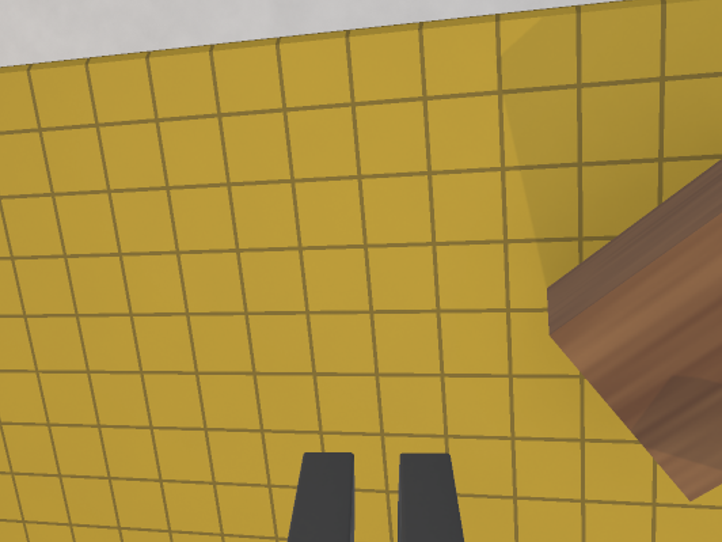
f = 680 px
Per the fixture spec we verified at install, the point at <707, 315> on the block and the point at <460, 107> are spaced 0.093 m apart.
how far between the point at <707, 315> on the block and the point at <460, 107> 0.093 m
